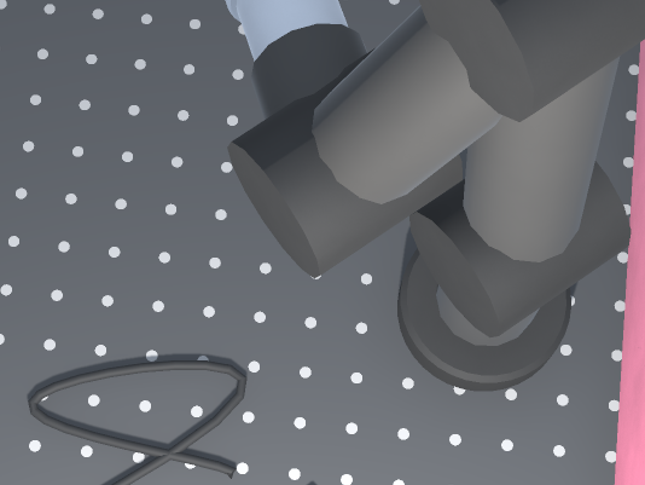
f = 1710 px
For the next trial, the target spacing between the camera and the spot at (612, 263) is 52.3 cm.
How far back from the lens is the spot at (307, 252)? 89.3 cm
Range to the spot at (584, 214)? 95.1 cm
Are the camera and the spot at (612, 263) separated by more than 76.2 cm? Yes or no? yes
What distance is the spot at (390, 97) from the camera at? 80.8 cm
